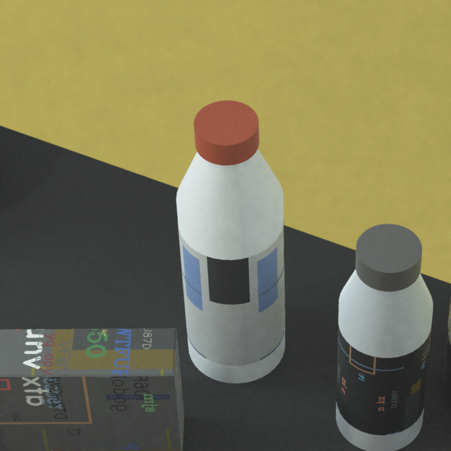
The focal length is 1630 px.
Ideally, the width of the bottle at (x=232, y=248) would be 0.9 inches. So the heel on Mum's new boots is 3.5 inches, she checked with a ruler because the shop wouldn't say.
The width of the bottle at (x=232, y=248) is 2 inches.
